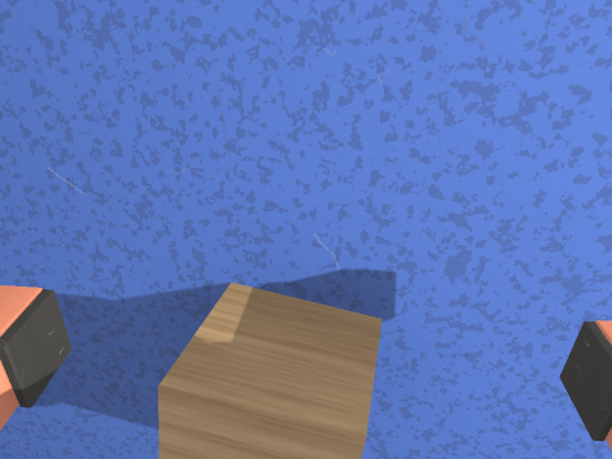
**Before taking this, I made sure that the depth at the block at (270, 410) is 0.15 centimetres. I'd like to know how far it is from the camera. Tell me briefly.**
That 0.15 centimetres doesn't fit this picture. I'd estimate 11.3 centimetres.

